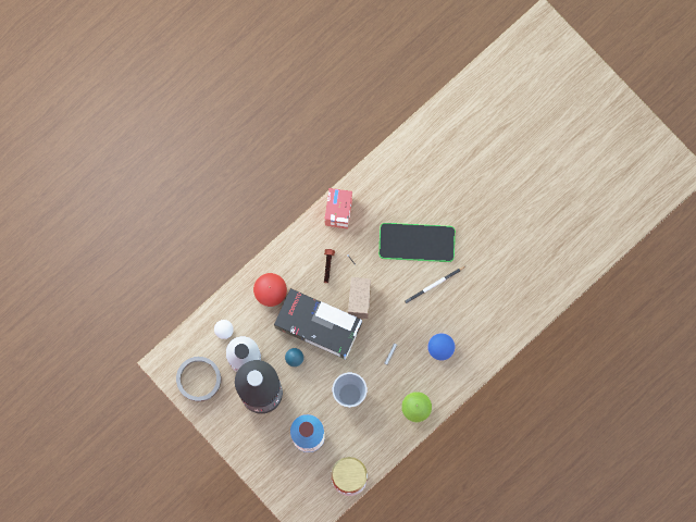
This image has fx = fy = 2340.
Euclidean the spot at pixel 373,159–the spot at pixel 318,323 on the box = 38 cm
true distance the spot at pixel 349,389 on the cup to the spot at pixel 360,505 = 74 cm
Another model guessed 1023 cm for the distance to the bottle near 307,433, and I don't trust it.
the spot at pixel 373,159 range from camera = 495 cm
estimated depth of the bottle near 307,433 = 468 cm
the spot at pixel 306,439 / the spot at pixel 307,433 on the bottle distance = 3 cm
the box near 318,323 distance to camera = 484 cm
